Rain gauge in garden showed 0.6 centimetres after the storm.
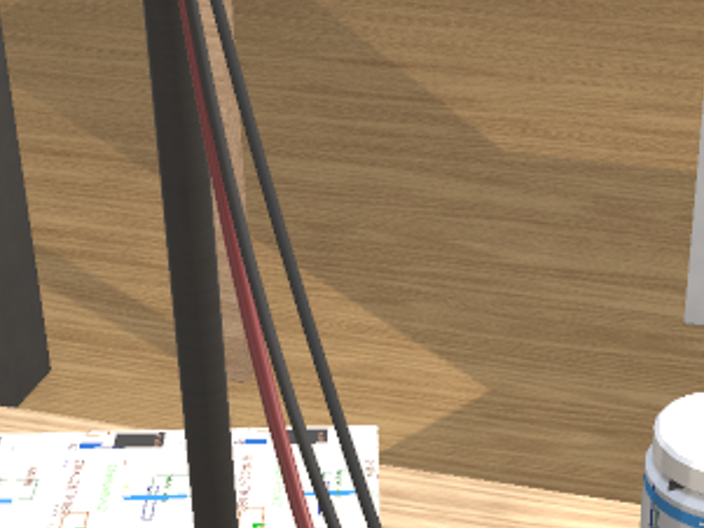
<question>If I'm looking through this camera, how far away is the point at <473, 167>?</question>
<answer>341.7 centimetres</answer>
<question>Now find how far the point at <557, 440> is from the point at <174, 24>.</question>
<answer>211.5 centimetres</answer>
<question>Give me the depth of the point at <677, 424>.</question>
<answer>65.4 centimetres</answer>
